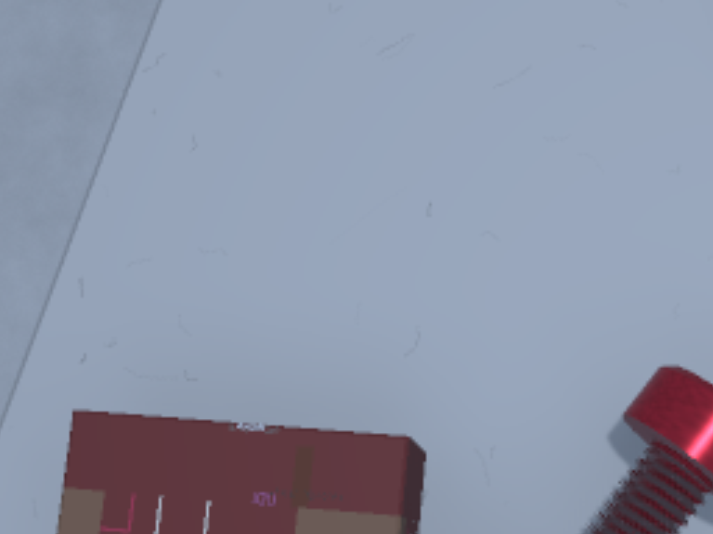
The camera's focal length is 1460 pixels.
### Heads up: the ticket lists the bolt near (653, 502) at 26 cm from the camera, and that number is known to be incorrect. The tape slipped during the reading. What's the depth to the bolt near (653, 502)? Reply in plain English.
The bolt near (653, 502) sits 33.9 cm from the camera.

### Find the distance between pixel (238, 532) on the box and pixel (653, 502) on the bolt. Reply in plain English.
The distance from pixel (238, 532) on the box to pixel (653, 502) on the bolt is 9.7 cm.

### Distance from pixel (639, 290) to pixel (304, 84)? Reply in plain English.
Measured point to point, pixel (304, 84) and pixel (639, 290) are 10.7 cm apart.

